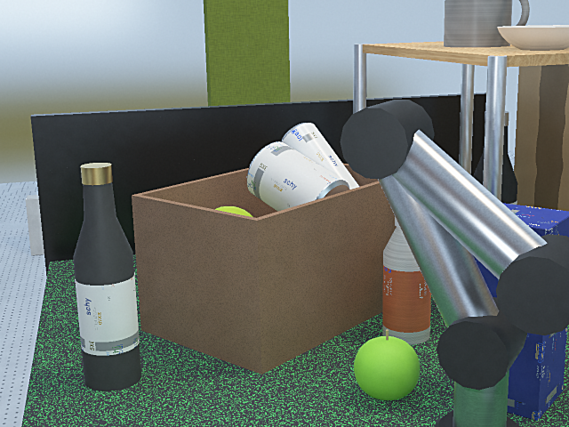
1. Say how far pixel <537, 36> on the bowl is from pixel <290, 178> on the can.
around 13.2 inches
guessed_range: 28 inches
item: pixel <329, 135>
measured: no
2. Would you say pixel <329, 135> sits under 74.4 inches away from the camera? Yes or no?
yes
